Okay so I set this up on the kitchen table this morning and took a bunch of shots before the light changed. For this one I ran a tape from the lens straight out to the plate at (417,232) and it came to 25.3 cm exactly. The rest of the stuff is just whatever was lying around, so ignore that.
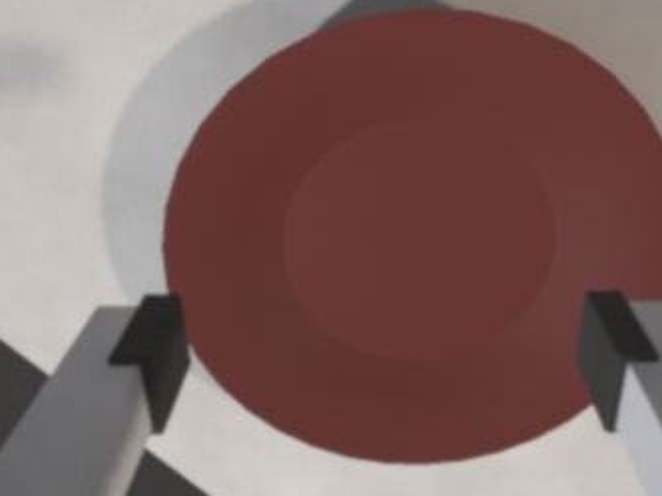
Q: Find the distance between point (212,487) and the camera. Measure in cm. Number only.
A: 32.3
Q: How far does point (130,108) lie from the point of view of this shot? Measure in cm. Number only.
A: 24.2
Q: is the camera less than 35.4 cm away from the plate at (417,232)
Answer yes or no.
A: Yes
